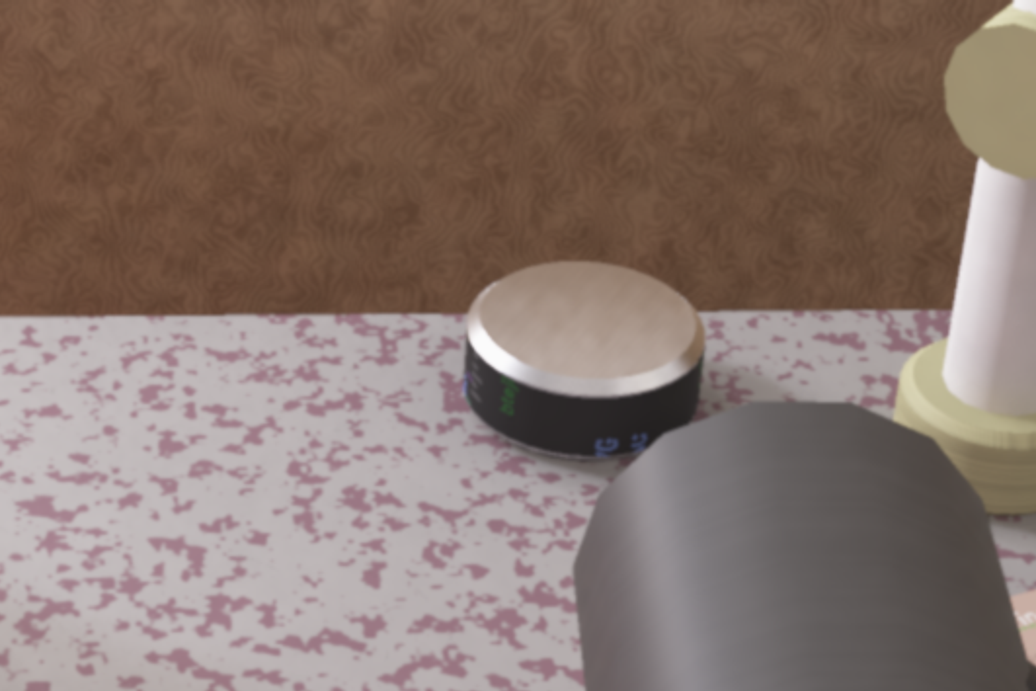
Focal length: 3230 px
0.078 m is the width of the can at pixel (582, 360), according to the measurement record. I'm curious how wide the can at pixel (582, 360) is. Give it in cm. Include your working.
Real span = 7.8 cm, as given
No estimate is needed, so the answer is 7.8 cm.
